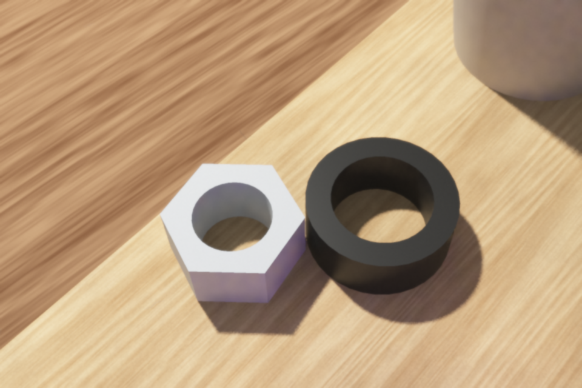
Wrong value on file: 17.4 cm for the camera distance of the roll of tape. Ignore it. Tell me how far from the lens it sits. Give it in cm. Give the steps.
Actual span ≈ 4.6 cm
Opposite edges: (305, 215), (458, 215)
Span in the image = 458 - 305 = 153 px
Focal length ≈ 740 px
Distance from the camera = focal length · actual span / span in the image = 740 · 4.6 / 153 = 22.2 cm
